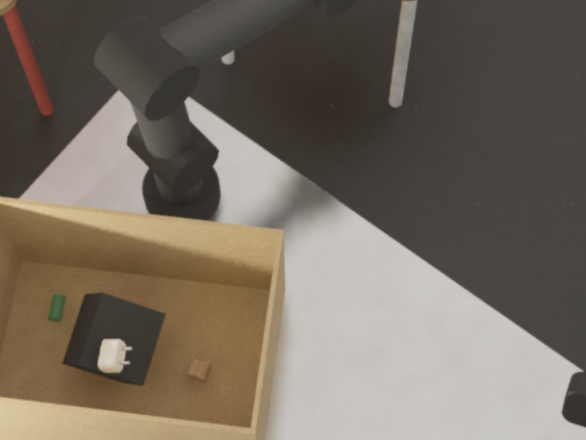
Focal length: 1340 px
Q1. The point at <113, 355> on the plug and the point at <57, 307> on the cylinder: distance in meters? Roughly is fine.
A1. about 0.2 meters

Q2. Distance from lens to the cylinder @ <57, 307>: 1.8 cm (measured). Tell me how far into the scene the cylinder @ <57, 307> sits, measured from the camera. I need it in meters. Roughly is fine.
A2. Roughly 1.8 meters. The 1.8 cm figure must have the wrong number or unit.

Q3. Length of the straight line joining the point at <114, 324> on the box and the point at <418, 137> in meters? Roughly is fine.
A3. about 1.3 meters

